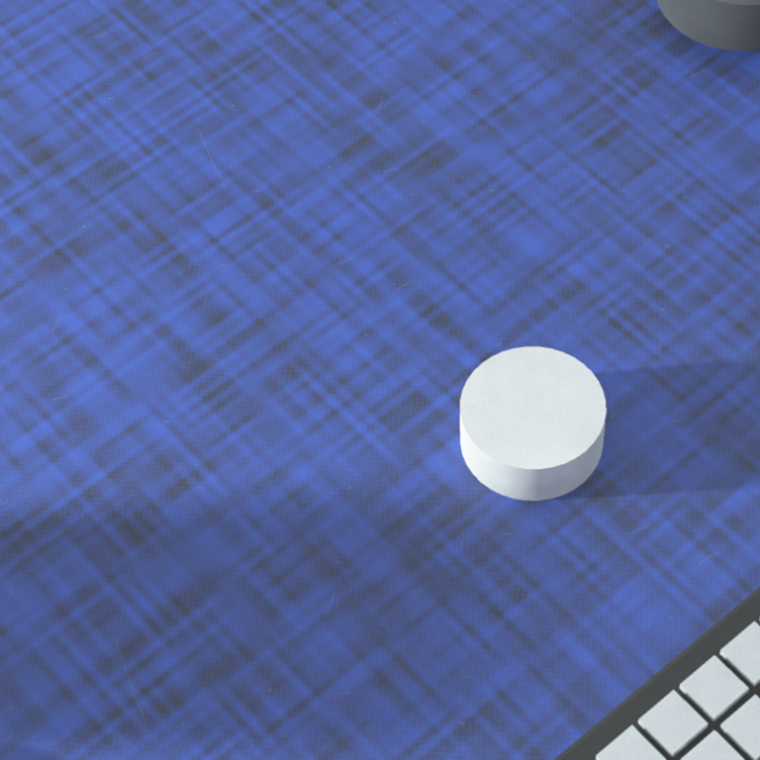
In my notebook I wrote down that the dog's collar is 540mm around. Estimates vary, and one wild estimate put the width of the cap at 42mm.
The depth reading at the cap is 701mm.
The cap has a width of 51mm.
